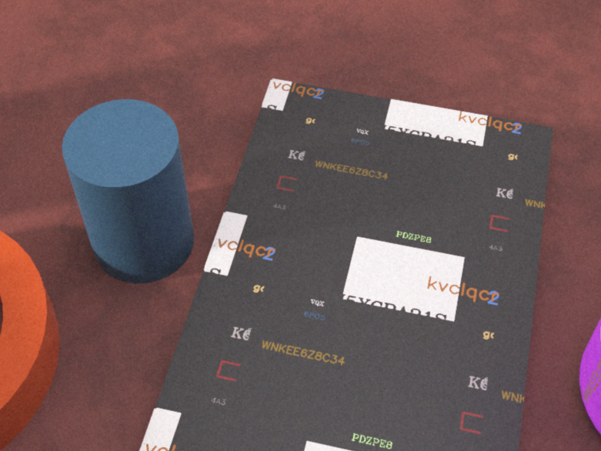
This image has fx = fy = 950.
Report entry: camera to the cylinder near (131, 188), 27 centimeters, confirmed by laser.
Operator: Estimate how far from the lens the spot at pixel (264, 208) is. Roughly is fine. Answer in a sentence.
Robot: The scene depth at the spot at pixel (264, 208) is 31 centimeters.
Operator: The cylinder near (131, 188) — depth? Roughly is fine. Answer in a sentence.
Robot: The z-distance from the camera to the cylinder near (131, 188) is 27 centimeters.
